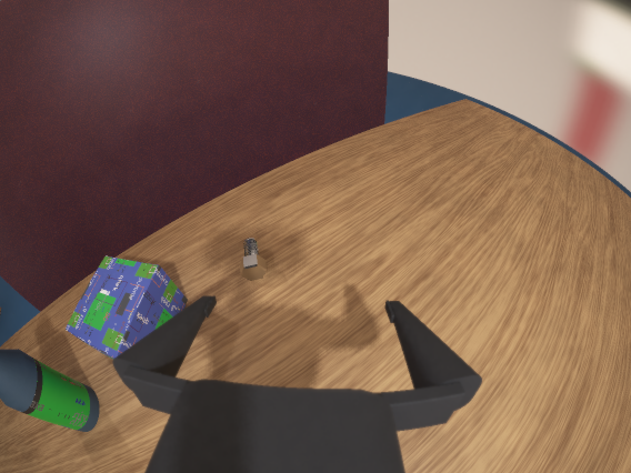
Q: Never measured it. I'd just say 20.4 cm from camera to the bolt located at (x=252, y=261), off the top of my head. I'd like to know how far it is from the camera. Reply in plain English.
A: Roughly 25.9 cm from the viewpoint.
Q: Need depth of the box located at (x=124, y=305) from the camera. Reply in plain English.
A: Approximately 18.1 cm.
